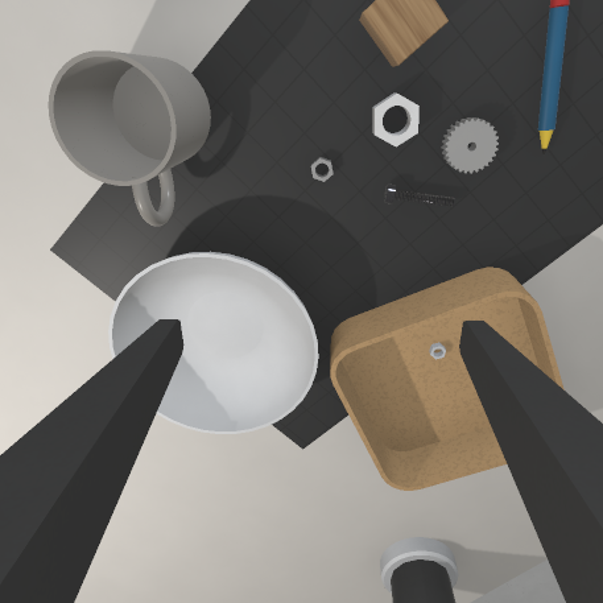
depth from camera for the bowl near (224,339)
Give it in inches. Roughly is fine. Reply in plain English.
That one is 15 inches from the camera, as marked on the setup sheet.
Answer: The bowl near (224,339) sits 15 inches from the camera.
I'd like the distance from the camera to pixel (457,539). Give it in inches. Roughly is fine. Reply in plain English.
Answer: Pixel (457,539) has a depth from the camera of 19 inches.
